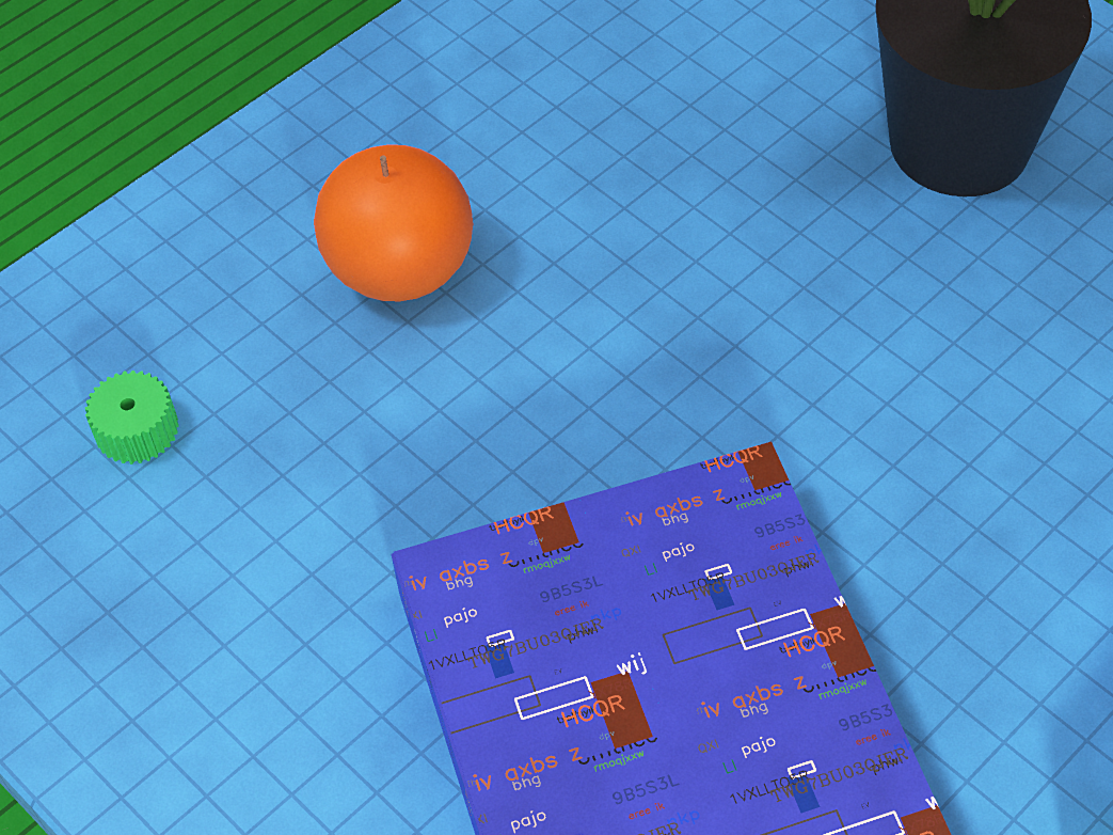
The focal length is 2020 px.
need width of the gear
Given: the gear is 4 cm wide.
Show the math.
Real size ≈ 4.0 cm, as given
So the width is 4.0 cm.
